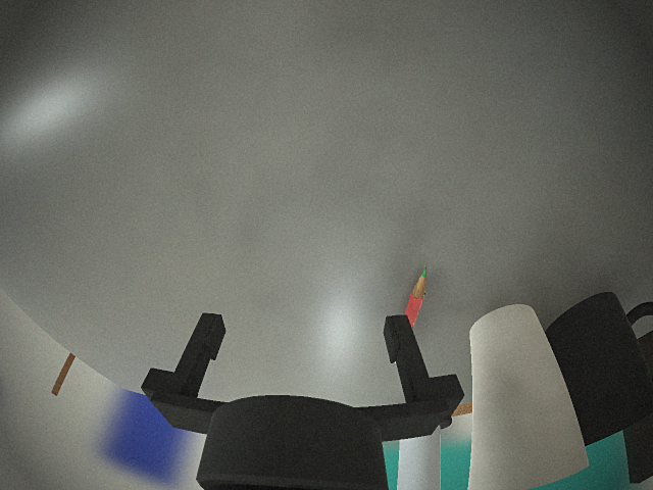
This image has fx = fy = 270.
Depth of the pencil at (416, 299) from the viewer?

0.132 m.

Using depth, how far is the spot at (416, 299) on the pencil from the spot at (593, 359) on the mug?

0.134 m.

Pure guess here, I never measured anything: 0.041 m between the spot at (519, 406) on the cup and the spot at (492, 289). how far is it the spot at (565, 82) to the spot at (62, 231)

0.319 m.

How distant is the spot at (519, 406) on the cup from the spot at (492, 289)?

0.066 m.

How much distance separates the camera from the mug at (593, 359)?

0.102 m.

